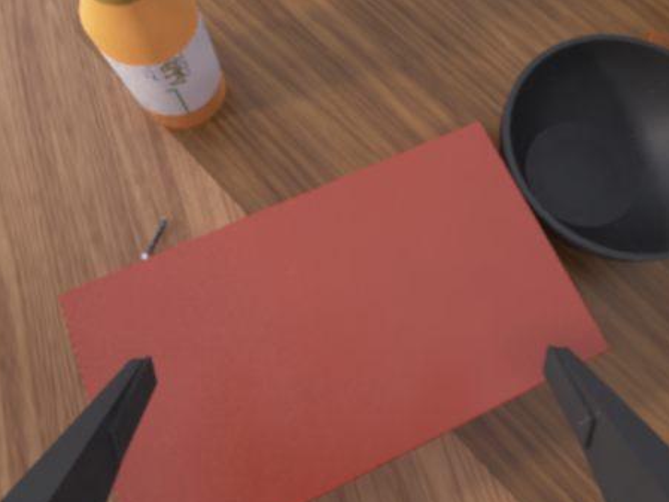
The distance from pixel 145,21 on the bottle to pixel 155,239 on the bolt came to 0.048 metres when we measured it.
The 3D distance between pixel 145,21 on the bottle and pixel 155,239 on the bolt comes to 0.048 metres.
